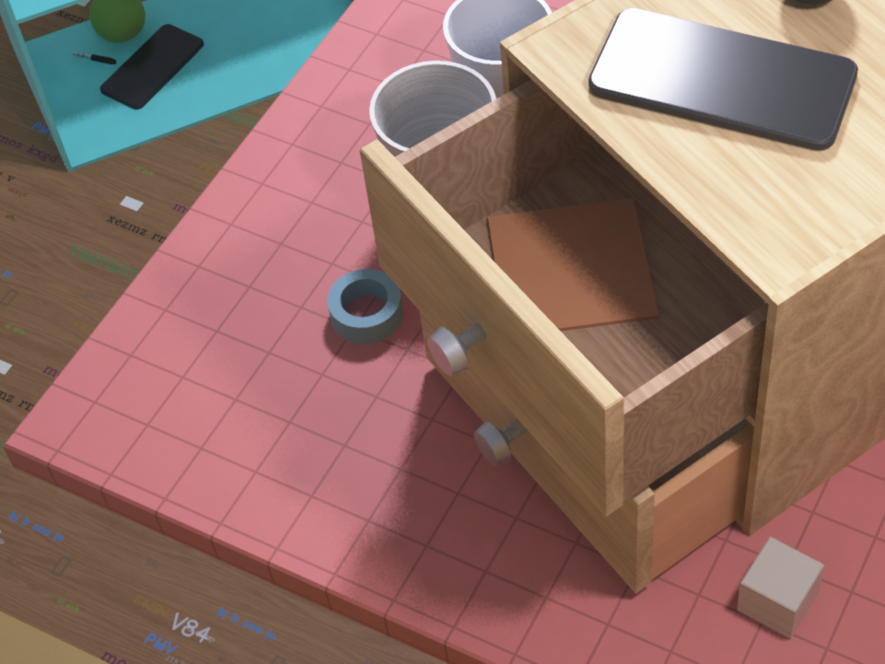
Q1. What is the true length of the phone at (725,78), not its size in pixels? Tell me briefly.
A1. around 0.142 m

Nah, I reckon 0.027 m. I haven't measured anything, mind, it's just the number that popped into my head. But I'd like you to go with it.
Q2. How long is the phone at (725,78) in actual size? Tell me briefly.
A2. 0.142 m.

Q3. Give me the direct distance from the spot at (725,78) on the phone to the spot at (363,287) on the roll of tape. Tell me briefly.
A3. Roughly 0.337 m.

